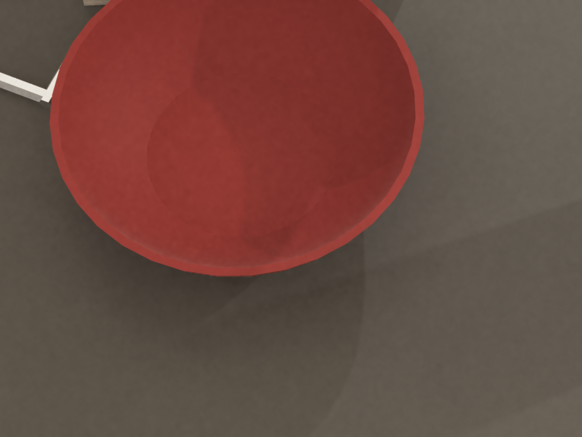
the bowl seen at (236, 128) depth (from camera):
562 millimeters
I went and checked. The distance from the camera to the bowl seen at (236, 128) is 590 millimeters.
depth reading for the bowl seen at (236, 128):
590 millimeters
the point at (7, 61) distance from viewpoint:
611 millimeters
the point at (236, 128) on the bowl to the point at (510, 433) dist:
156 millimeters
